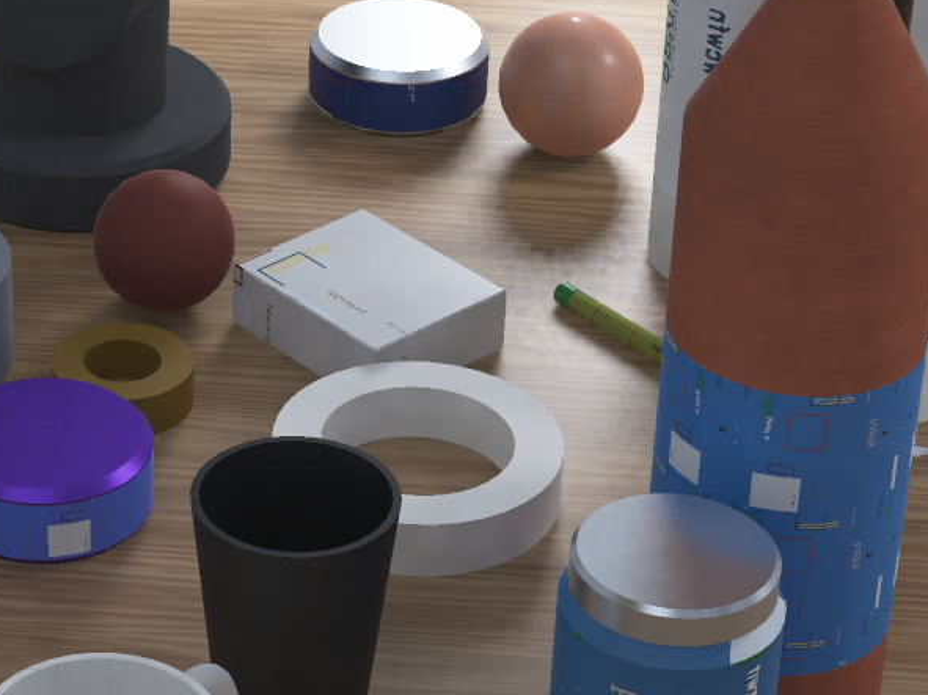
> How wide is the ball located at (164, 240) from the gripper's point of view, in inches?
approximately 2.3 in
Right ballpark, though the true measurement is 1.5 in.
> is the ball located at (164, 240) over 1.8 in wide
nope
